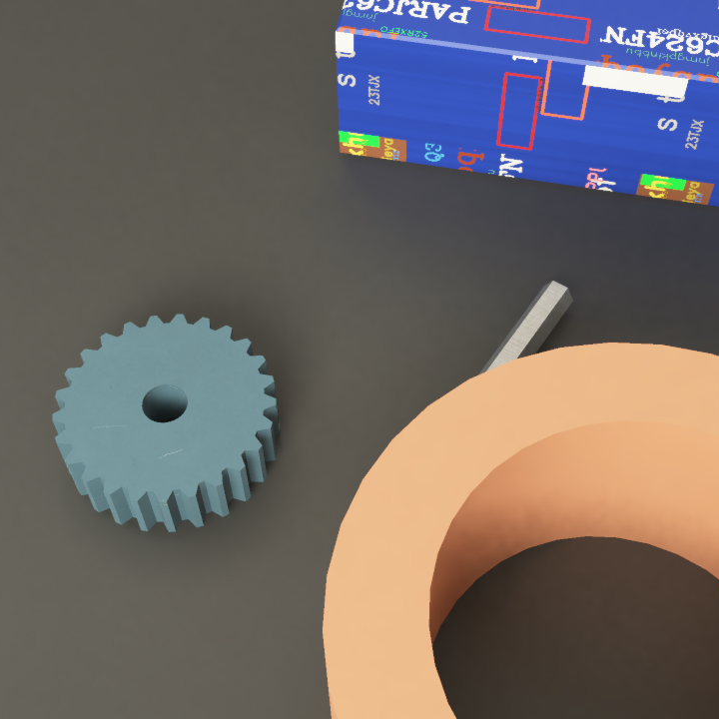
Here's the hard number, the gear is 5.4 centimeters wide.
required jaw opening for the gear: 5.4 centimeters.
